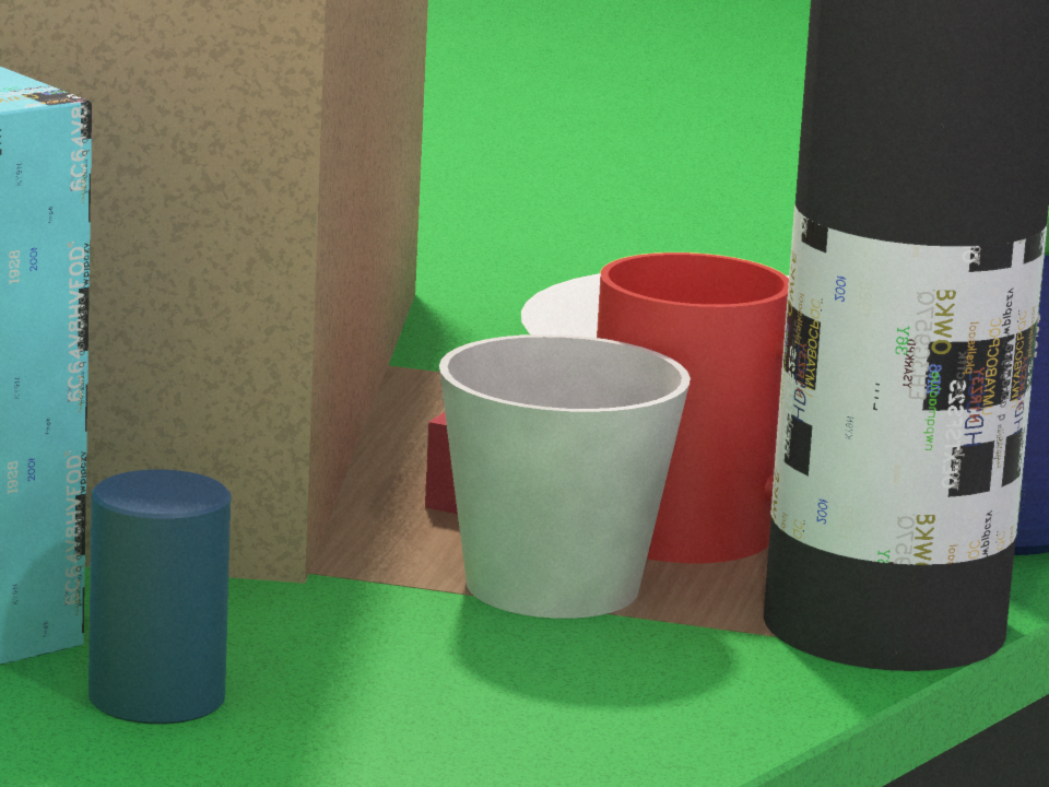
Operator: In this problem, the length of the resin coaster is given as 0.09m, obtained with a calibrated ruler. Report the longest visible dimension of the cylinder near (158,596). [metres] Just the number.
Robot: 0.08
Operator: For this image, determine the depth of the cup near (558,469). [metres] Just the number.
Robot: 1.29
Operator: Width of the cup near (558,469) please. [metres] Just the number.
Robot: 0.08
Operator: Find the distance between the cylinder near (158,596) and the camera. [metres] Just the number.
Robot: 1.19
